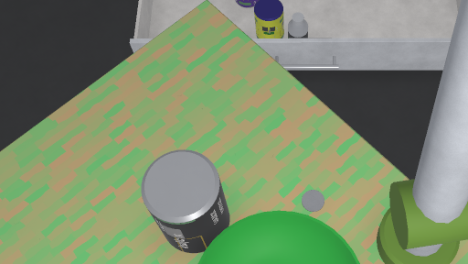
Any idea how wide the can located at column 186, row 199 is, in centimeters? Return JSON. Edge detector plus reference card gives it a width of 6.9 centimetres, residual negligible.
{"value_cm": 6.9}
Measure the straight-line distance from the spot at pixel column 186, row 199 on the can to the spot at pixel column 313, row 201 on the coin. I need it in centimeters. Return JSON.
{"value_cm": 16.8}
